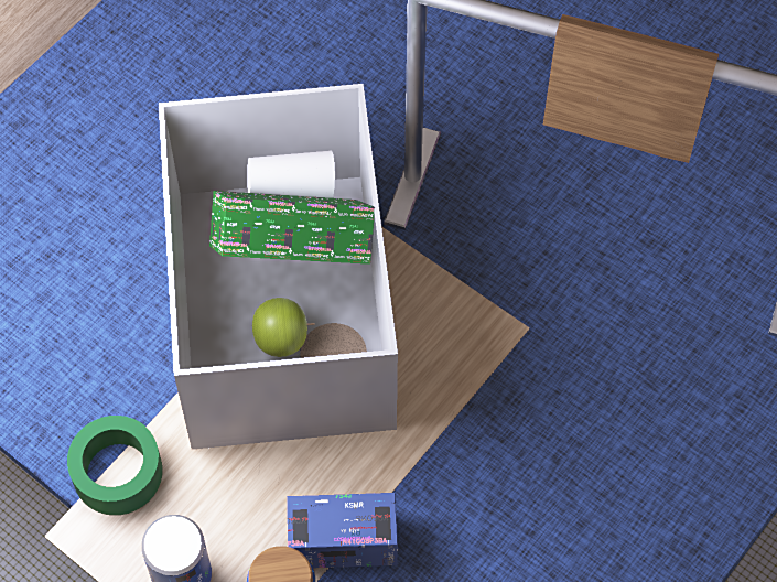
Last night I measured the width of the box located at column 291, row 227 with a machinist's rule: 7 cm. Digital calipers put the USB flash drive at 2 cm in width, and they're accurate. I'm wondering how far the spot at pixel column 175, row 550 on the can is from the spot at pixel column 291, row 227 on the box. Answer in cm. 37 cm
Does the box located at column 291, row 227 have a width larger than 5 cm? Yep
